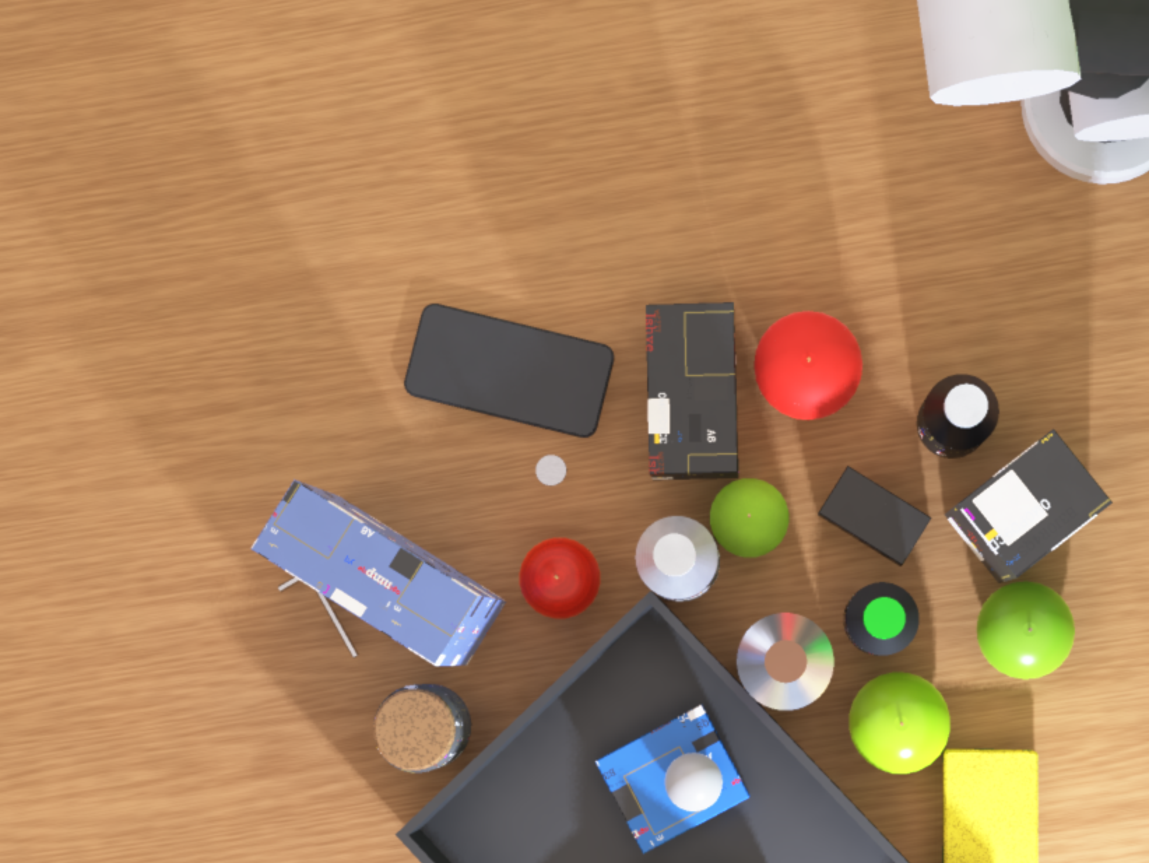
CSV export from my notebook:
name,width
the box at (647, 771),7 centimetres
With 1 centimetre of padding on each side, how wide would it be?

9 centimetres

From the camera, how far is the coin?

roughly 171 centimetres

